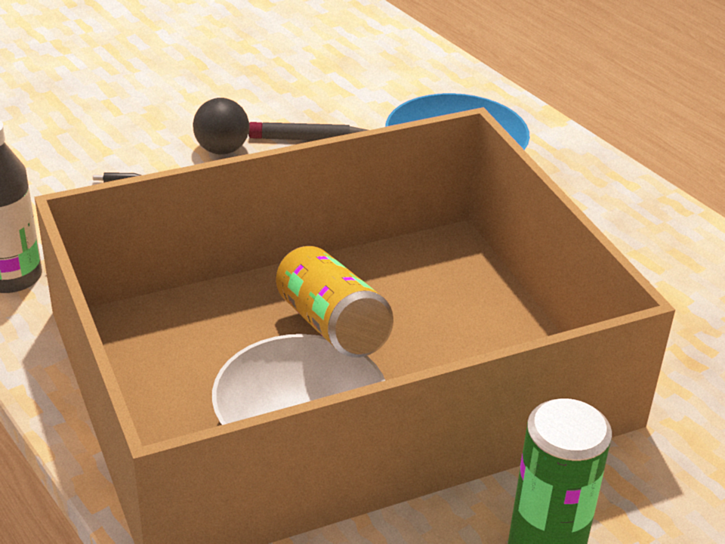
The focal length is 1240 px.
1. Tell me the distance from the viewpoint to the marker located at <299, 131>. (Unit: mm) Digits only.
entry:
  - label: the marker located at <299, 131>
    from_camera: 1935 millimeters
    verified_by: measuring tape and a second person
1935
